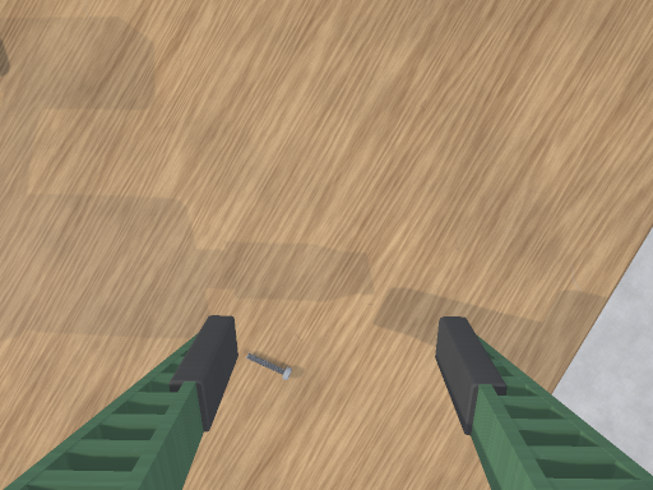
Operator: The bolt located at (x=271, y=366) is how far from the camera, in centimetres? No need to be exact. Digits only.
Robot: 18
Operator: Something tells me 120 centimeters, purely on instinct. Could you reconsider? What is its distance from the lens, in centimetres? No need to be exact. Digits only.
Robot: 18
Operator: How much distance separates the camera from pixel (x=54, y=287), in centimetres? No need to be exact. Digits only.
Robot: 19
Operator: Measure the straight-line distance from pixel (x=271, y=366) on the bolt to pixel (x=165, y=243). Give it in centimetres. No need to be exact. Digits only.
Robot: 8
